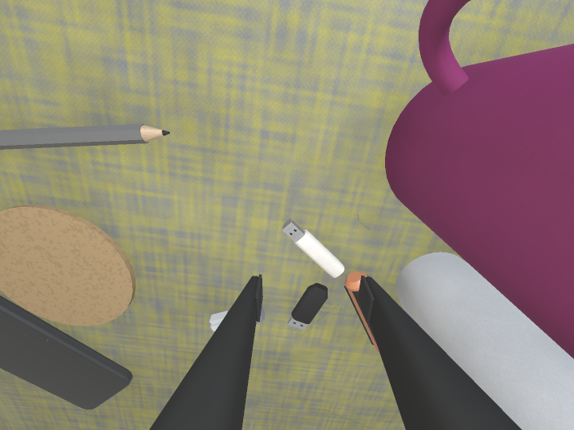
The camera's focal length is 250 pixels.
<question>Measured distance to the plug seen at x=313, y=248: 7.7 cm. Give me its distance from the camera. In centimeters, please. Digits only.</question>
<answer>7.7</answer>
